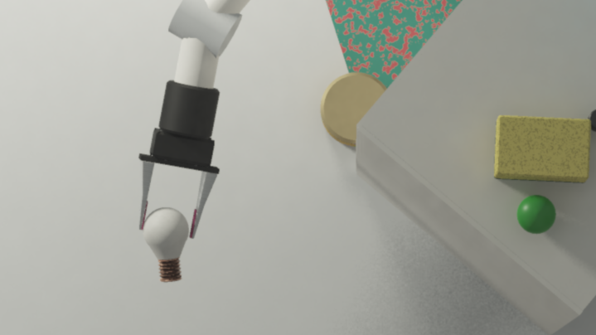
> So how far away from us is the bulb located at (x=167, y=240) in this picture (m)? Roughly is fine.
Maybe 3 m.
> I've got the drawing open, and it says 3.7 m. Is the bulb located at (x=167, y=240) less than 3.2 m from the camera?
No.
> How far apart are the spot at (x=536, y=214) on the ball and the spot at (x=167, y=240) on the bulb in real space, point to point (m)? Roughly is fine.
Straight line: 0.6 m.
